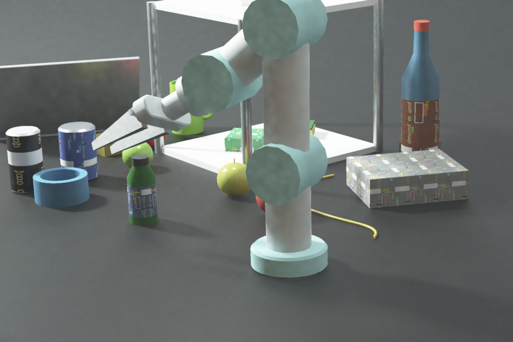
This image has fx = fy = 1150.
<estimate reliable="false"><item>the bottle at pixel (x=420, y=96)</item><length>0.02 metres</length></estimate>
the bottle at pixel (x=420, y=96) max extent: 0.26 metres
